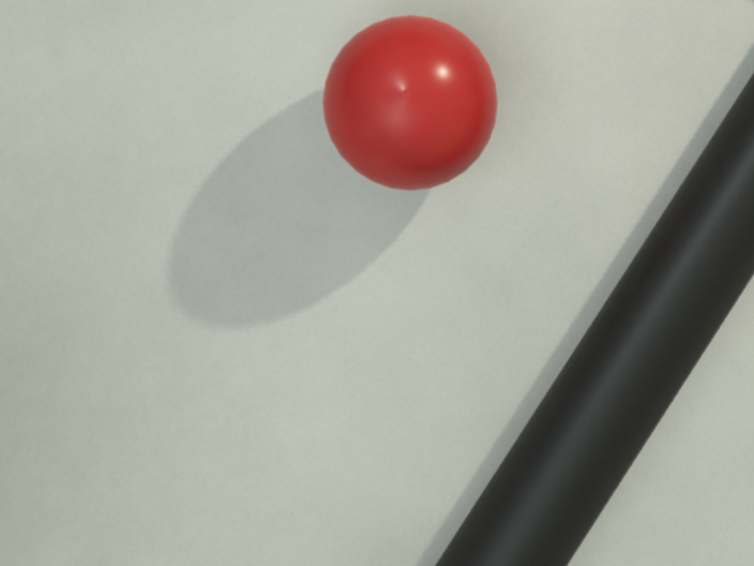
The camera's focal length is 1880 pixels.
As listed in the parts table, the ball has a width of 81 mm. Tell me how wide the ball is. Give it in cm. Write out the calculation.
Physical span = 8.1 cm (as stated)
Answer: 8.1 cm
